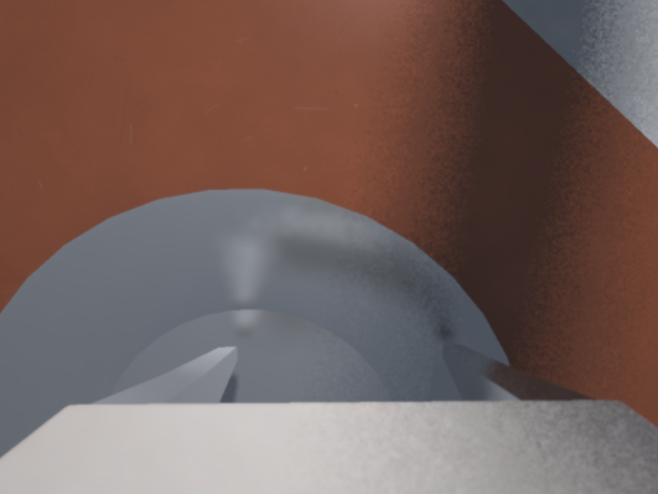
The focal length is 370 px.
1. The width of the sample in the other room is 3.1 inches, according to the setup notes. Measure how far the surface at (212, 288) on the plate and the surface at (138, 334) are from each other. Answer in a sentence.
Measured in 3D, the distance from the surface at (212, 288) on the plate to the surface at (138, 334) is 1.4 inches.
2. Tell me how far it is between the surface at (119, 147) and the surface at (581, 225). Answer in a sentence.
Measured in 3D, the distance from the surface at (119, 147) to the surface at (581, 225) is 7.5 inches.
